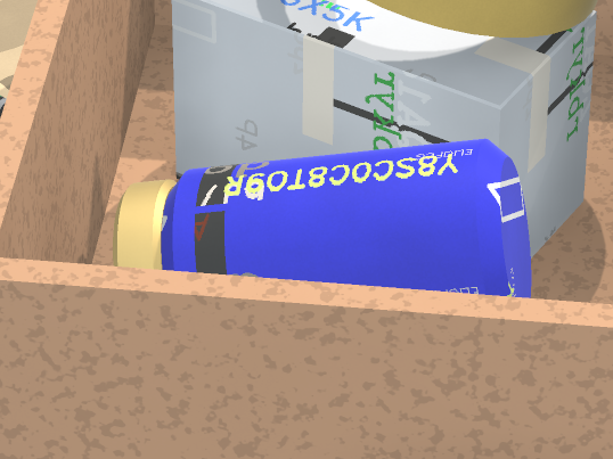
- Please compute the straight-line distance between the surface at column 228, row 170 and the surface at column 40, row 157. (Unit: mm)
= 58
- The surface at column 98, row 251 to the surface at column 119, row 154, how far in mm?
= 51
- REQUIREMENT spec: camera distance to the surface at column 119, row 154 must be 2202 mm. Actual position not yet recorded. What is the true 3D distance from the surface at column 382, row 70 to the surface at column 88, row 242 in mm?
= 116
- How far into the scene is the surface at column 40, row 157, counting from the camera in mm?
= 976
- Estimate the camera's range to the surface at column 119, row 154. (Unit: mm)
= 1135
